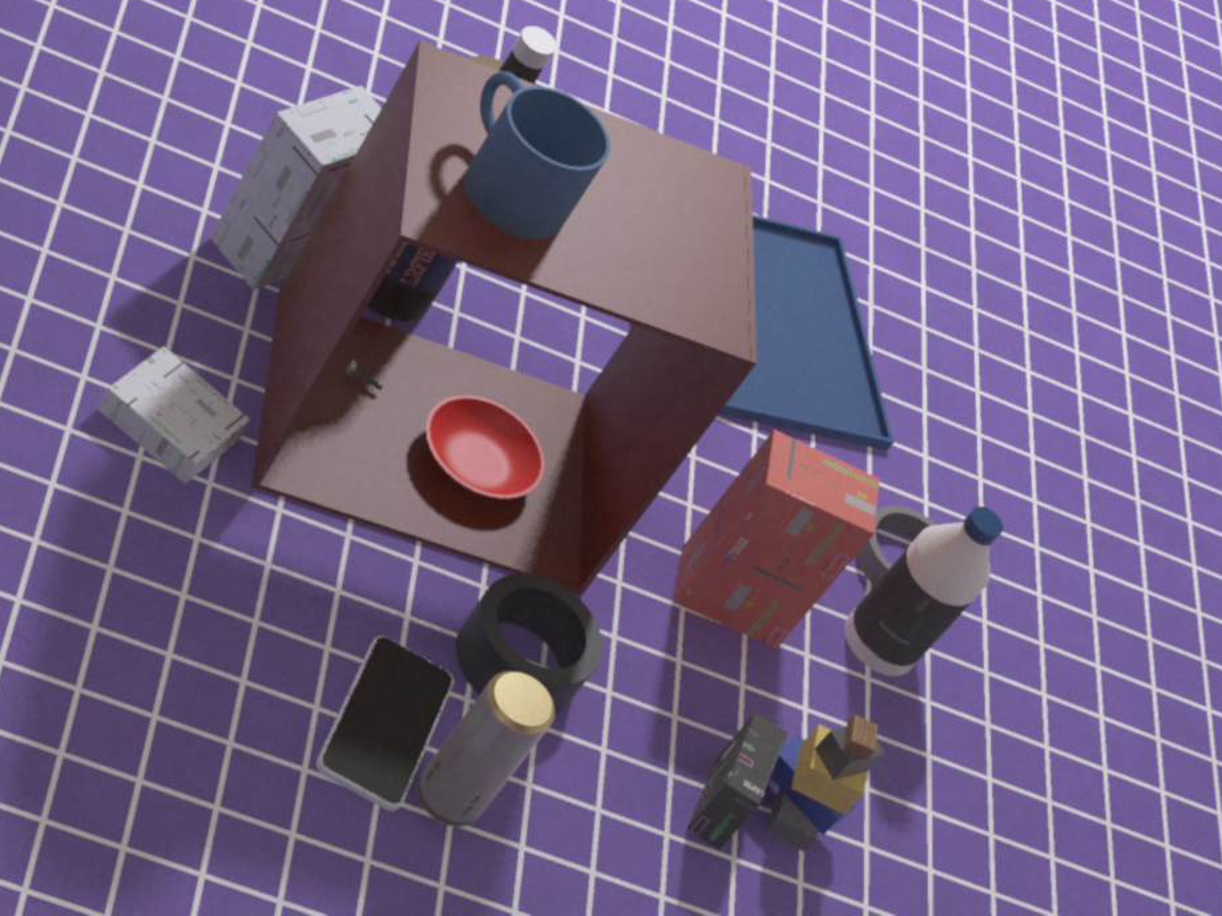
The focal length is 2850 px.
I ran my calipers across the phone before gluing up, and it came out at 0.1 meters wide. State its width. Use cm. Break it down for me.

True size ≈ 10.0 cm (your figure)
No estimate is needed, so the answer is 10.0 cm.
